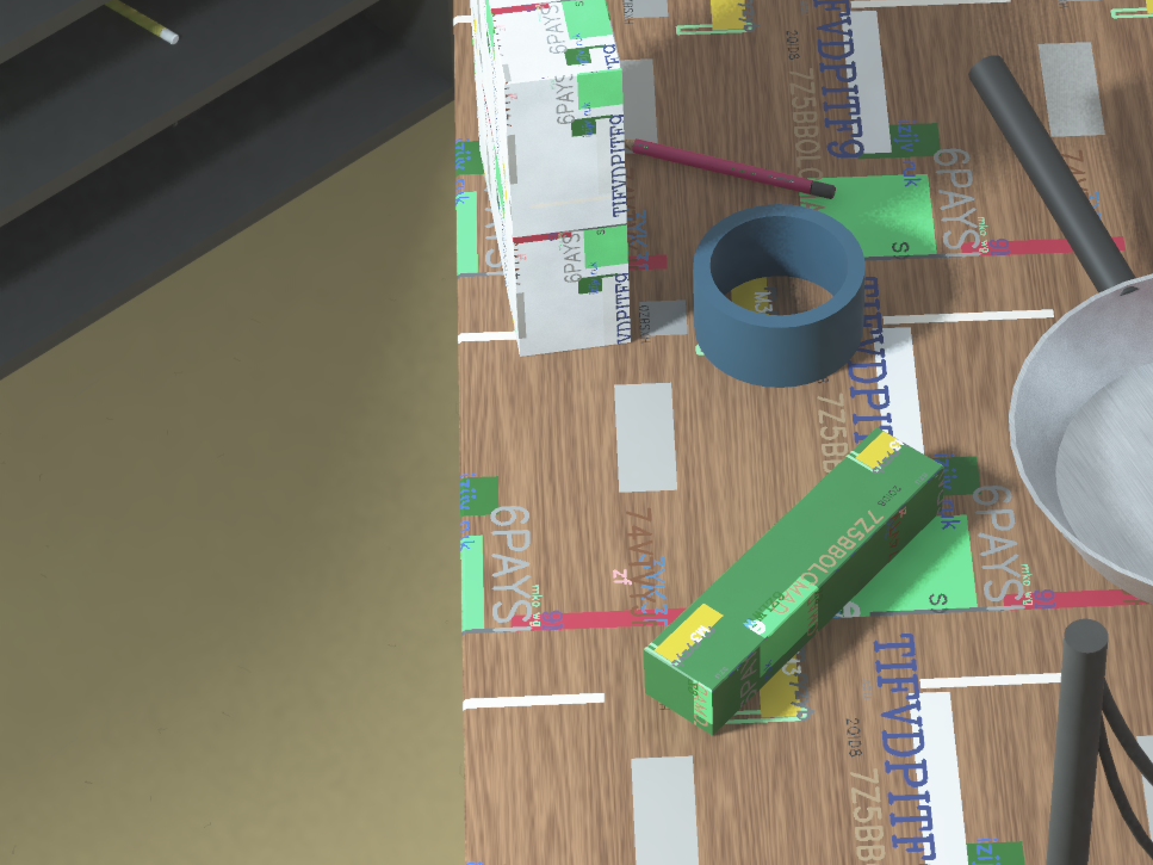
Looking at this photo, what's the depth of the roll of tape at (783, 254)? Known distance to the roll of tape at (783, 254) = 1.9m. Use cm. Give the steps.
Depth = 190.0 cm (from the question)
So the depth is 190.0 cm.
